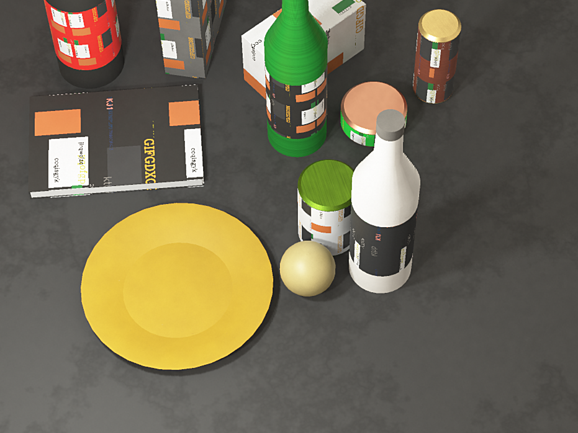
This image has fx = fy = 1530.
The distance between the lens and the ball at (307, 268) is 1.8 m.
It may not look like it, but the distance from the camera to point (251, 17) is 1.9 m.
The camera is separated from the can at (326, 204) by 1.6 m.
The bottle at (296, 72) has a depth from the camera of 1.7 m.
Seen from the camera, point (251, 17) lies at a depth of 1.9 m.
